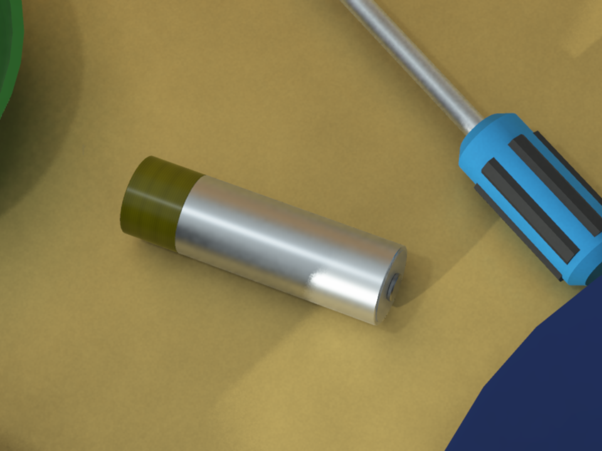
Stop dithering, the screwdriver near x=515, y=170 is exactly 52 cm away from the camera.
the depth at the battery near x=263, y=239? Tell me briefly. 52.3 cm.
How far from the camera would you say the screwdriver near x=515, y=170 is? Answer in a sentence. It's 52 cm, as stated.
